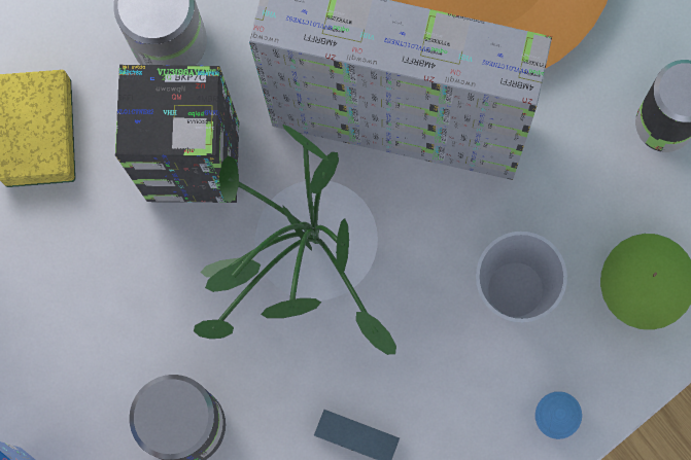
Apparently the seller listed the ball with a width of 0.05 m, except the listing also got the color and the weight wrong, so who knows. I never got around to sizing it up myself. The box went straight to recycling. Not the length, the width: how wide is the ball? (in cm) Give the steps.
Depth ≈ 165.2 cm
Endpoints: (536, 415), (581, 415)
Apparent size = 581 - 536 = 45 px
Focal length ≈ 1970 px
Real size = depth · apparent size / focal length = 165.2 · 45 / 1970 = 3.8 cm
